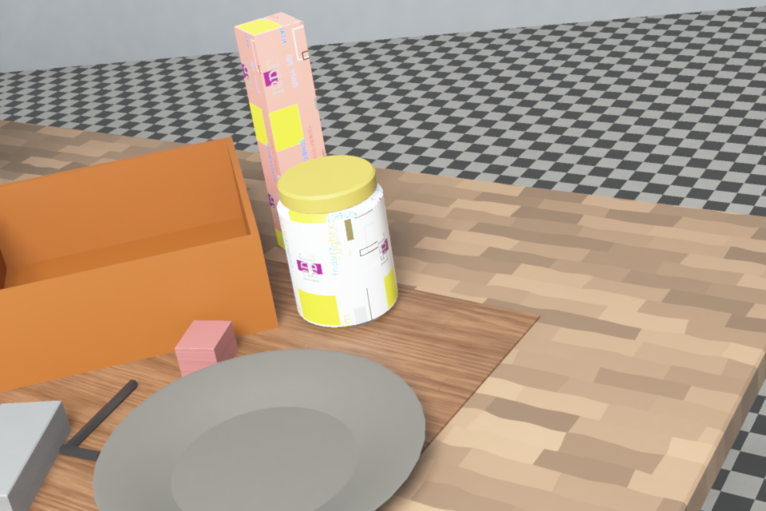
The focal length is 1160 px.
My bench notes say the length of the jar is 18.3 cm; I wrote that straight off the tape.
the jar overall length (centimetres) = 18.3
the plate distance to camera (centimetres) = 106.8
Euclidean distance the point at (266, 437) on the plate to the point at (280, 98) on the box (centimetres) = 41.1
